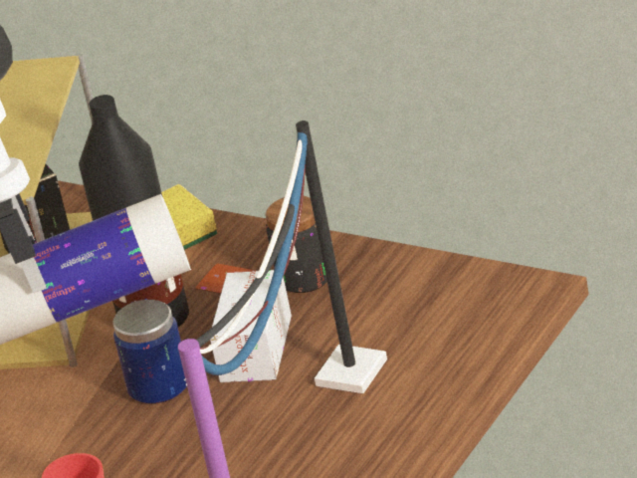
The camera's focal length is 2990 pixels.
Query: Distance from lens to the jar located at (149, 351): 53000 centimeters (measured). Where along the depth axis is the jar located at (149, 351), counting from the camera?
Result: That 53000 centimeters doesn't fit this picture. I'd estimate 345 centimeters.
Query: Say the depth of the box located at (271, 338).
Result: Around 349 centimeters.
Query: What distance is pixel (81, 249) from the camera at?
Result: Roughly 320 centimeters from the viewpoint.
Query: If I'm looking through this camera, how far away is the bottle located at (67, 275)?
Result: It's 320 centimeters away.
